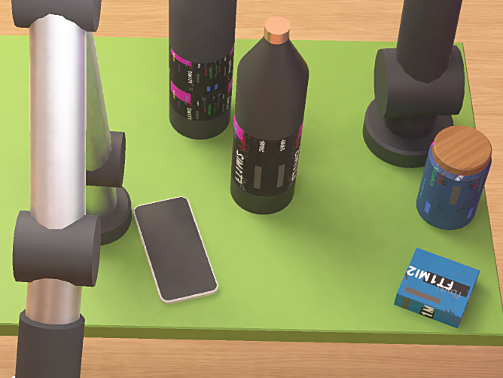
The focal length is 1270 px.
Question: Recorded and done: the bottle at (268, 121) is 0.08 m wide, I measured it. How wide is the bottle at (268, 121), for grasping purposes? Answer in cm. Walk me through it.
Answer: Real span = 8.0 cm (given)
Answer: 8.0 cm
